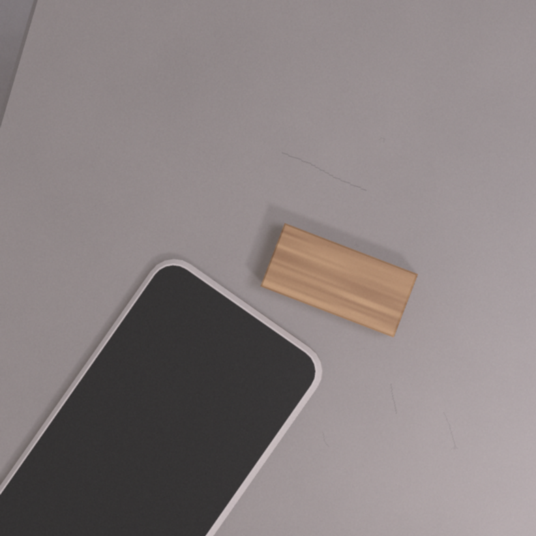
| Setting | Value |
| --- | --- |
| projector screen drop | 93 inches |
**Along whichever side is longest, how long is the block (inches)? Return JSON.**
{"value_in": 1.8}

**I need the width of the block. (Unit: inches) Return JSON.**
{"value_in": 0.9}

